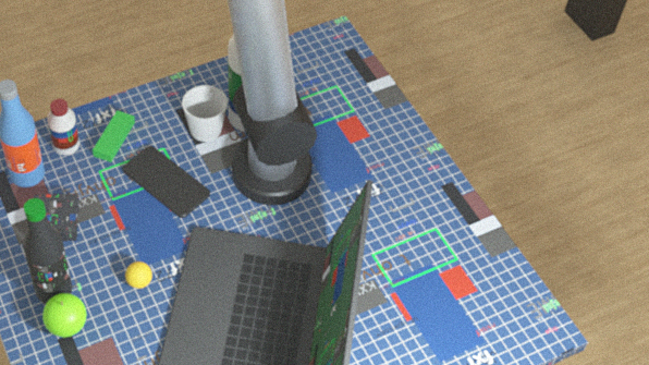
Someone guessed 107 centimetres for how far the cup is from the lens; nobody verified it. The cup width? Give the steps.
Distance ≈ 196.1 cm
Edge pixels: (185, 113), (224, 113)
Size in pixels = 224 − 185 = 39 px
Focal length ≈ 1090 px
Real size = distance × size in pixels / focal length = 196.1 × 39 / 1090 = 7.0 cm
